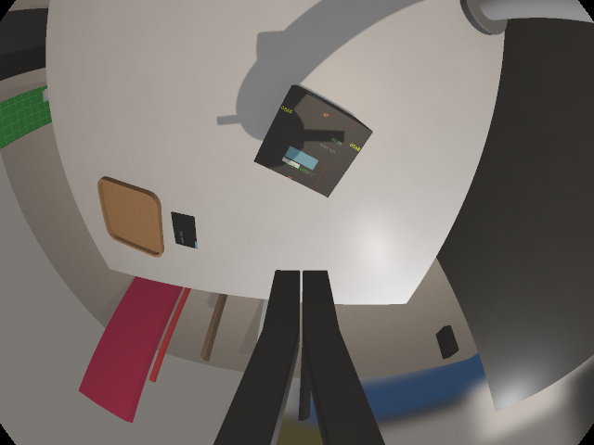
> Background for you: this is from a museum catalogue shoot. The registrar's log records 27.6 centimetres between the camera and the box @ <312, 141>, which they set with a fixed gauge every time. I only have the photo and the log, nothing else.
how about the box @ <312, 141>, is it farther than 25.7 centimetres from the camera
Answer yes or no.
yes
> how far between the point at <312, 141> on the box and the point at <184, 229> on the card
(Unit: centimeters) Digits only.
41.5
